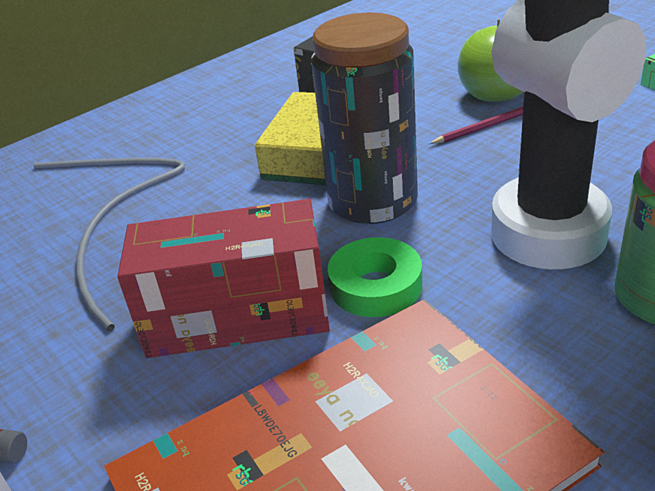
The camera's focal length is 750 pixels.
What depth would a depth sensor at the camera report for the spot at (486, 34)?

28.6 in or so.

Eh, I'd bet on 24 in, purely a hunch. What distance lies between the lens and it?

Somewhere near 28.6 in.

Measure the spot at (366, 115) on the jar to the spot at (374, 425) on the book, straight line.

About 9.1 in apart.

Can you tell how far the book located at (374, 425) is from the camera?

I'd estimate 17.1 in.

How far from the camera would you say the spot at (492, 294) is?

21 in.

